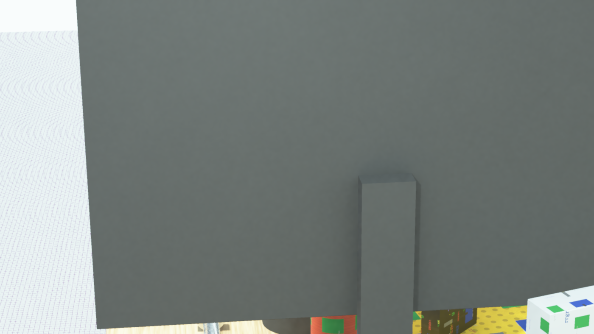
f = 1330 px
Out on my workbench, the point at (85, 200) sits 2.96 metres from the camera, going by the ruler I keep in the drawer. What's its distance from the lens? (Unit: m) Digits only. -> 2.96
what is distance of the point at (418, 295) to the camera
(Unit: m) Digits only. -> 1.03
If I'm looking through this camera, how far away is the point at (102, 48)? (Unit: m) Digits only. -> 0.94
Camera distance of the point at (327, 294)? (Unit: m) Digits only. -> 1.03
